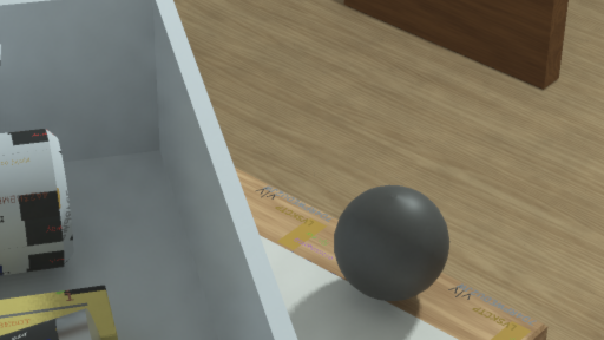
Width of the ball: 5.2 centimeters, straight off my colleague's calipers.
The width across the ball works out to 5.2 centimeters.
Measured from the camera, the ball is 73.4 centimeters away.
